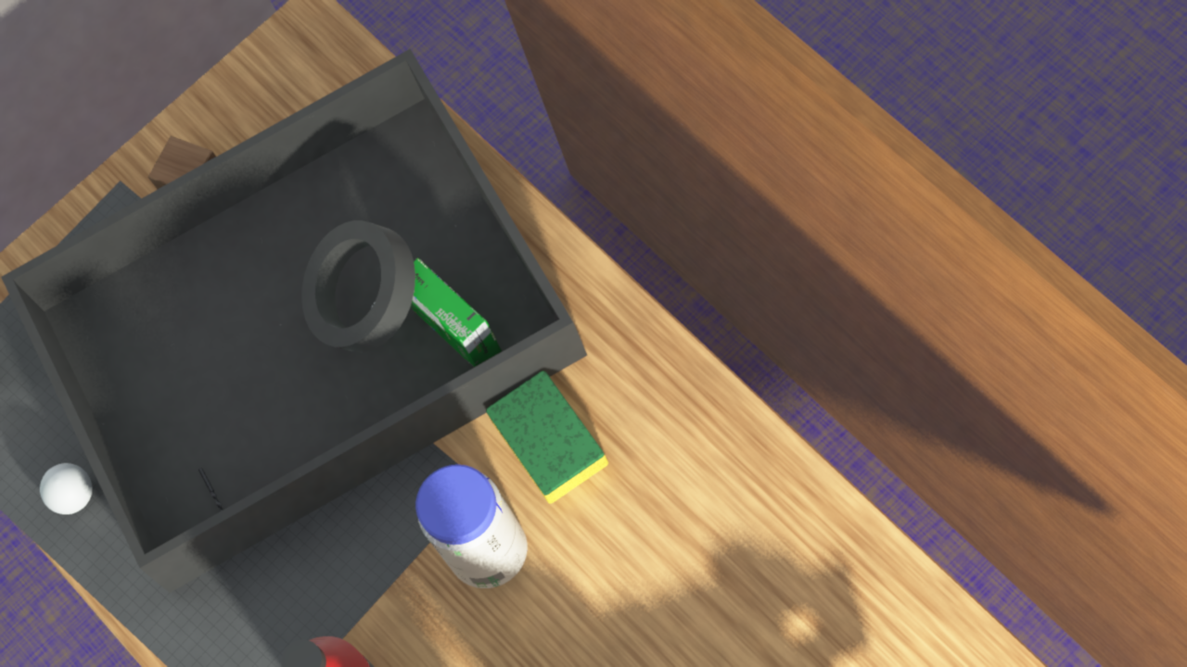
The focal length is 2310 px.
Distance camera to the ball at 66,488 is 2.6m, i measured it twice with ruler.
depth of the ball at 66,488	2.6m
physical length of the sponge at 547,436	0.13m
